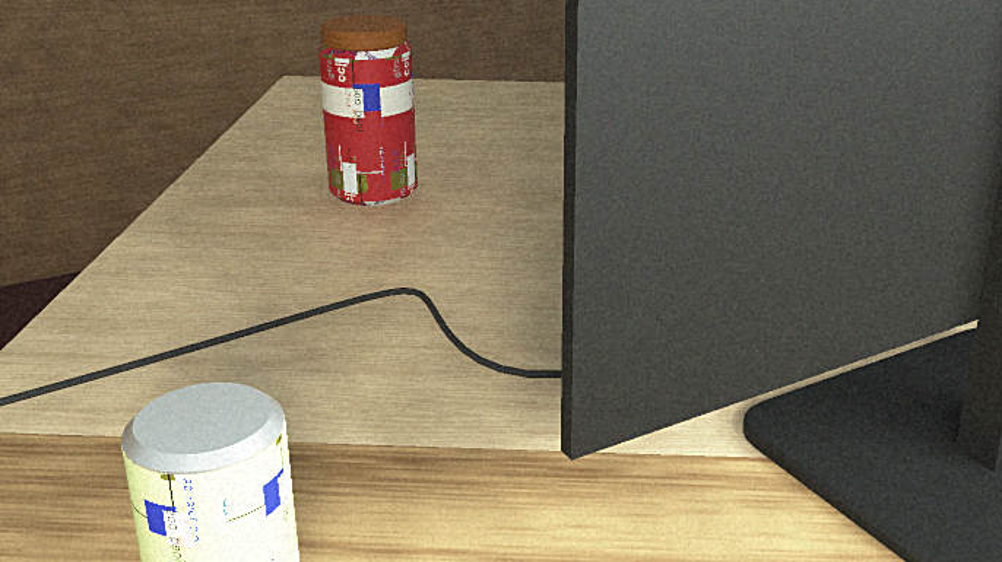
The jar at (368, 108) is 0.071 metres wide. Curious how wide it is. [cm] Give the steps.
Real size ≈ 7.1 cm (from the question)
So the width is 7.1 cm.
